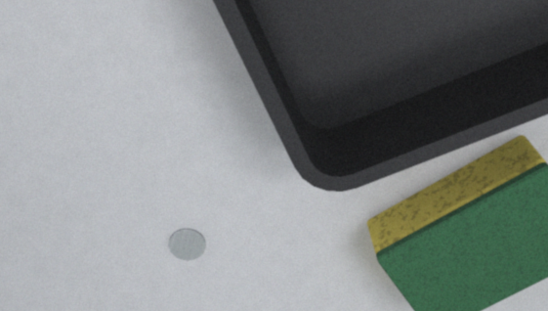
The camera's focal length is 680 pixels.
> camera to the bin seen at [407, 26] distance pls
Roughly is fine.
0.33 meters.
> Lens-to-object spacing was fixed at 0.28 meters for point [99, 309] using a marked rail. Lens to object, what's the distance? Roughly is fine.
0.28 meters.
